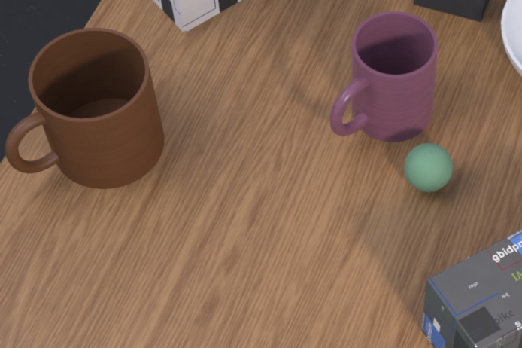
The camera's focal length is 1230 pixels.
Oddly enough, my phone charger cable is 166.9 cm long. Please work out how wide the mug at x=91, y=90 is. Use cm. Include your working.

Depth ≈ 95.1 cm
Endpoints: (31, 93), (161, 122)
Span in pixels = √((161 − 31)² + (122 − 93)²) = 133 px
True span = depth × span in pixels / focal length = 95.1 × 133 / 1230 = 10.3 cm
